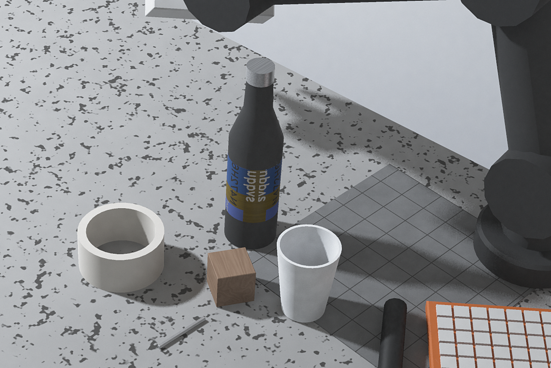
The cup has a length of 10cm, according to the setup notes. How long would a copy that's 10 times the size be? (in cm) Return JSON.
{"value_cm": 100}
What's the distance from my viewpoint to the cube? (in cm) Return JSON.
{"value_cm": 139}
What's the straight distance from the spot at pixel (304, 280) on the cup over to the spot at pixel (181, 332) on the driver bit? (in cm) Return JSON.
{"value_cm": 14}
